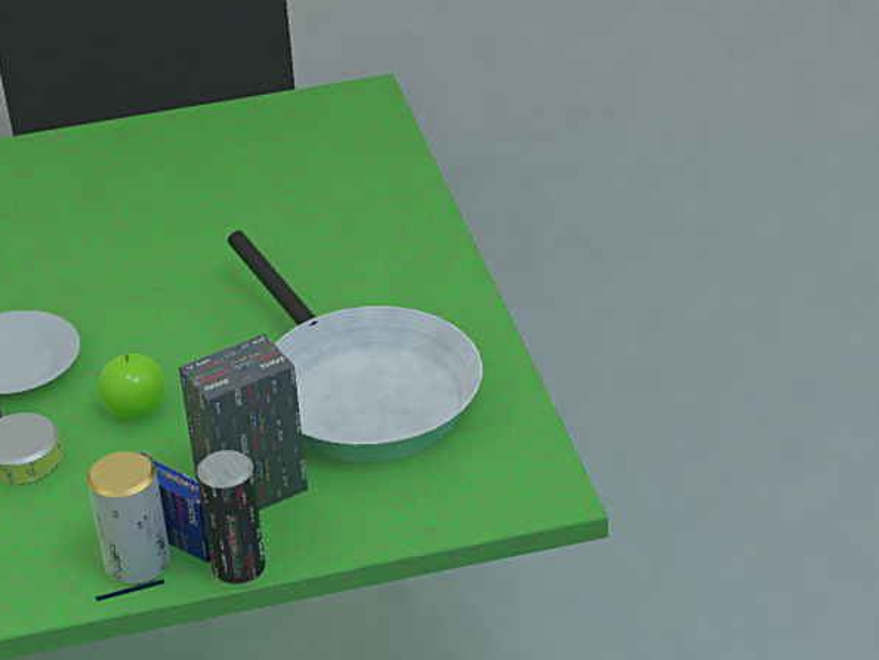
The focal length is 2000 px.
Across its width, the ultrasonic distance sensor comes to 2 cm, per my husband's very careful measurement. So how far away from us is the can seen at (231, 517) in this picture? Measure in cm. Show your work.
Physical span ≈ 5.2 cm
Edge pixels: (204, 521), (258, 513)
Apparent span = √((258 − 204)² + (521 − 513)²) = 55 px
Distance = focal length × physical span / apparent span = 2000 × 5.2 / 55 = 189.1 cm
